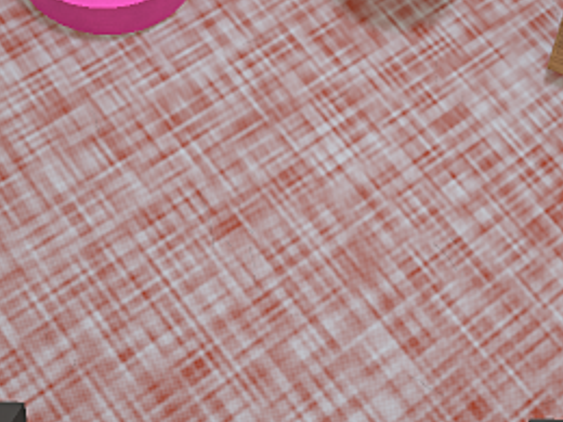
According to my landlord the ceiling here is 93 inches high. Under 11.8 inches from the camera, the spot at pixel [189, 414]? No
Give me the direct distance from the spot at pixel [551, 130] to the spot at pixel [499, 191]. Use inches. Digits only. 2
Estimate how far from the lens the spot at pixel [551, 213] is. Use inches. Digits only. 17.2
